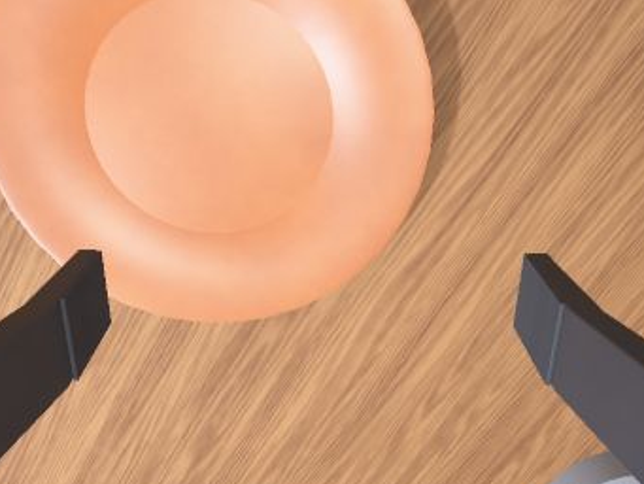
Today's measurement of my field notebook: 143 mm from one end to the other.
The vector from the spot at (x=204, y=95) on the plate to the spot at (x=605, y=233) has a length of 195 mm.
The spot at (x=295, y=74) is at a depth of 232 mm.
